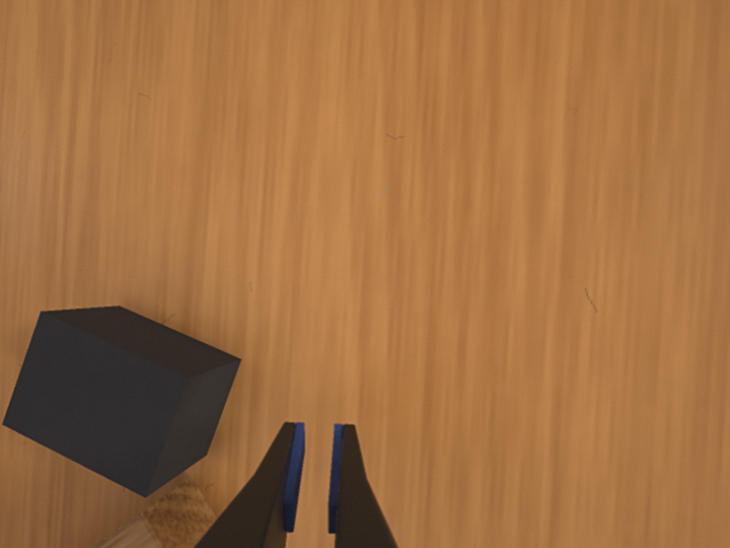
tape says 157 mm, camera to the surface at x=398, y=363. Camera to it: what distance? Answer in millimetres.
157 millimeters.
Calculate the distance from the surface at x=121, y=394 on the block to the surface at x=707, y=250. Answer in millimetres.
Approximately 169 millimeters.
